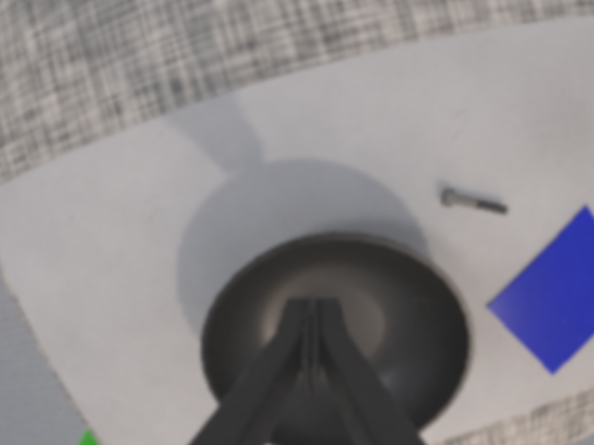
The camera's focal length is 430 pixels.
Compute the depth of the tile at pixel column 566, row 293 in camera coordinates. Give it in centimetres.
About 23.9 cm
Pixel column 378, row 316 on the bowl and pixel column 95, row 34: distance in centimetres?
About 23.3 cm
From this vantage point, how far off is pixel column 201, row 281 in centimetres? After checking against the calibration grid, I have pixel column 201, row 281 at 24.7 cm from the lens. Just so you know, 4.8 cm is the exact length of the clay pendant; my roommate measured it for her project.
24.7 cm
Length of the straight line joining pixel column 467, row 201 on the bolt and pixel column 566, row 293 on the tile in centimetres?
About 10.5 cm
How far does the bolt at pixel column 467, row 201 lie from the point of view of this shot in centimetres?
About 21.9 cm
